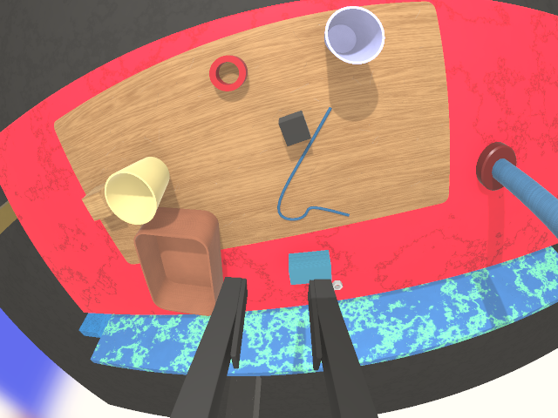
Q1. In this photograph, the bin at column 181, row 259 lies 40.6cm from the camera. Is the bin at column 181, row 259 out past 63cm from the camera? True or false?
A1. false

